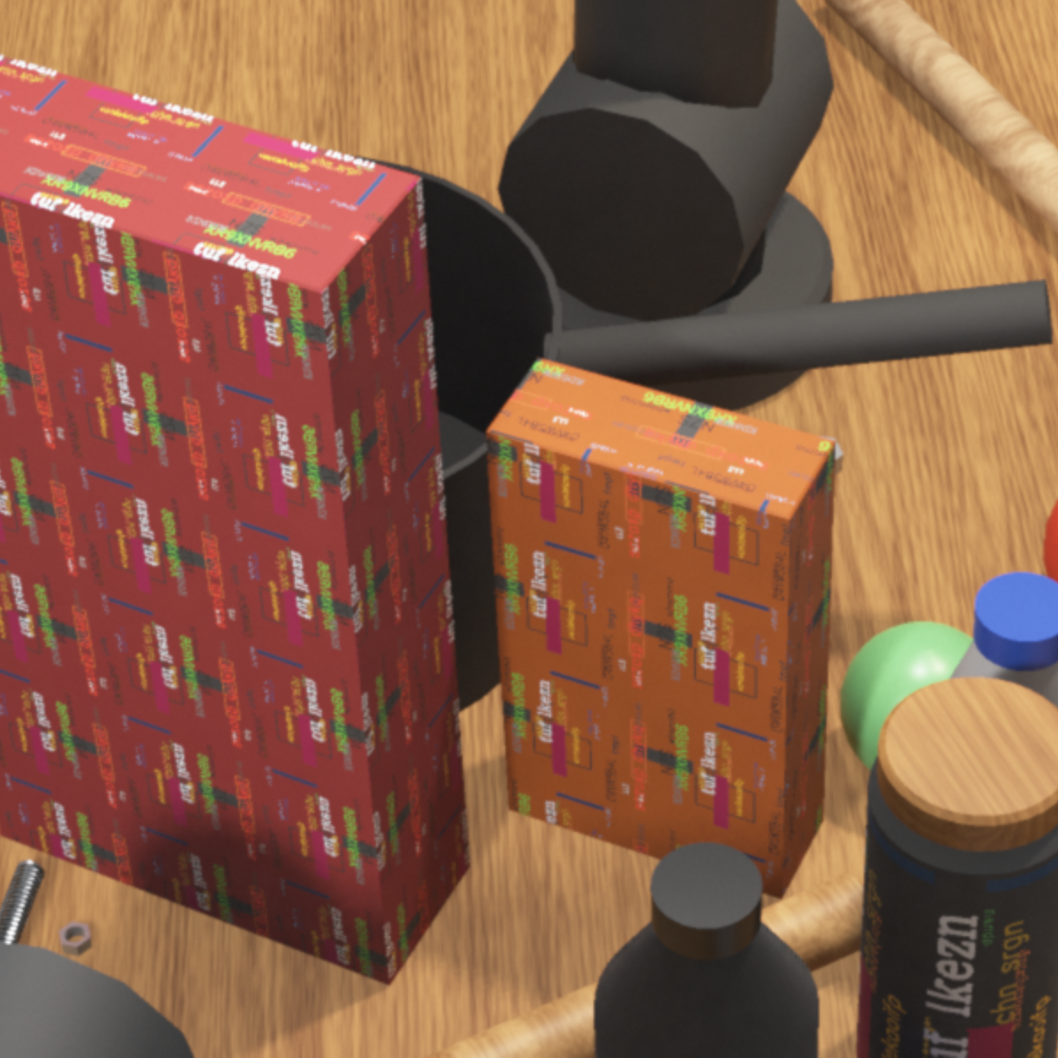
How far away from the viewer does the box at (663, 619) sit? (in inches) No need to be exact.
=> 41 in
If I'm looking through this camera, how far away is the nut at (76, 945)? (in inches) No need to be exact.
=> 43 in
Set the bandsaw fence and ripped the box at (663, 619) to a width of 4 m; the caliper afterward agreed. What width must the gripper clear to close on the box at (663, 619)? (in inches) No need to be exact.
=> Roughly 4 in. The 4 m figure must have the wrong number or unit.
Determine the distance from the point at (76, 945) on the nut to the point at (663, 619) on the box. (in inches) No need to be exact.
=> 9 in
